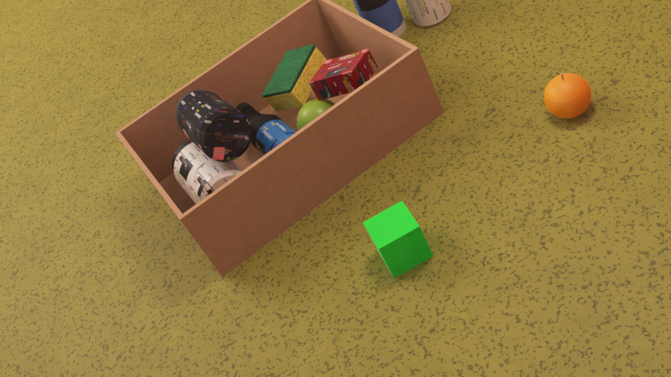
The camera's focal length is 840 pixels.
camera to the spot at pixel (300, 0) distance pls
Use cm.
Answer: 166.6 cm
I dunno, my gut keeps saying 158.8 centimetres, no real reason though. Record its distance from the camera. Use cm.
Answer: 166.6 cm
